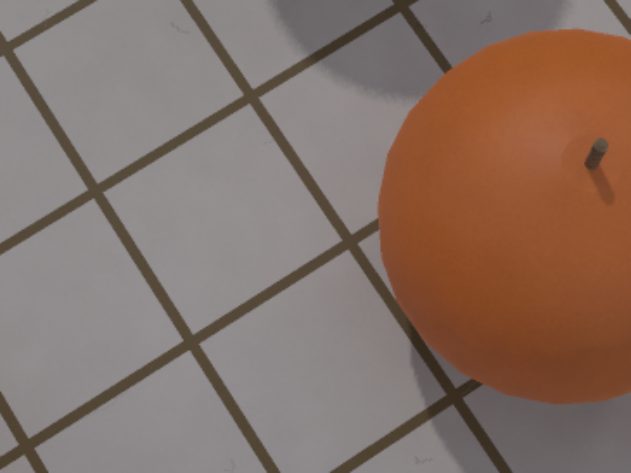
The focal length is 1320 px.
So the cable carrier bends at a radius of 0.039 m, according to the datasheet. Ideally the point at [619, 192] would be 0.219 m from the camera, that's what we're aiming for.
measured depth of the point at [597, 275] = 0.235 m
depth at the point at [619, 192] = 0.235 m
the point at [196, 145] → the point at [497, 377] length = 0.099 m
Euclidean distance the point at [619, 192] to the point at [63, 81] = 0.146 m
